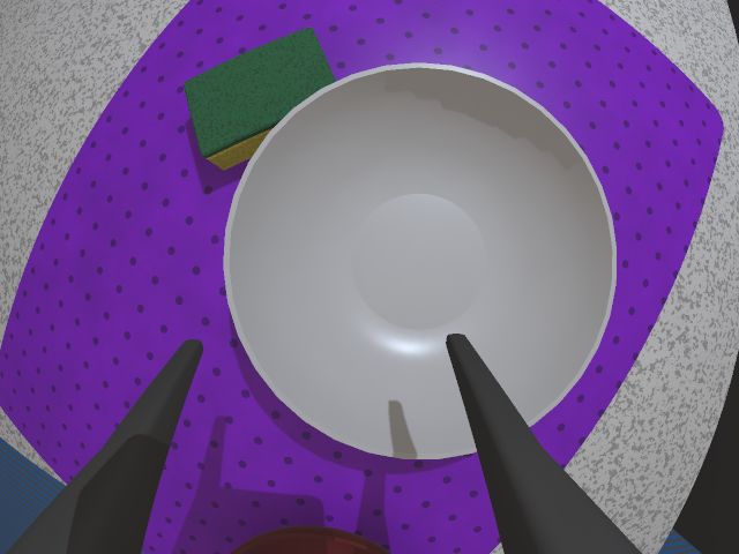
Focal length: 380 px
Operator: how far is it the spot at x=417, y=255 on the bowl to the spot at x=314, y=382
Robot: 9.1 centimeters
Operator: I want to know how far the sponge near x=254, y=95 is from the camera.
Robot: 19.1 centimeters
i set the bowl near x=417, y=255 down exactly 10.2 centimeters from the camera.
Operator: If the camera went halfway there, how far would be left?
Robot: 5.1 centimeters
